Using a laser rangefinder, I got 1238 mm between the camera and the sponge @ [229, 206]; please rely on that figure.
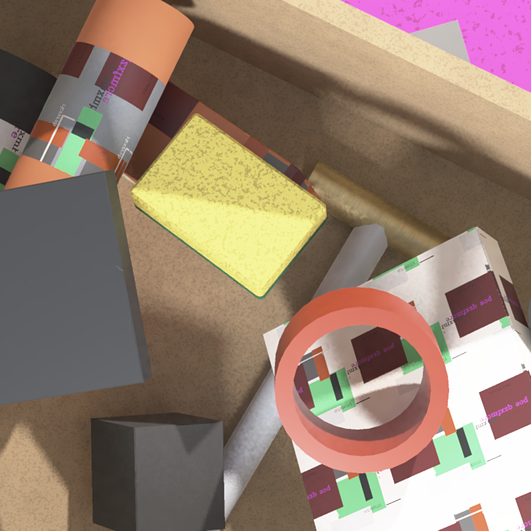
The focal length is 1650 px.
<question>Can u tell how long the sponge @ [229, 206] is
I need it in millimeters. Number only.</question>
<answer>131</answer>
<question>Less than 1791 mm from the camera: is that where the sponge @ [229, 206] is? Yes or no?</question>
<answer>yes</answer>
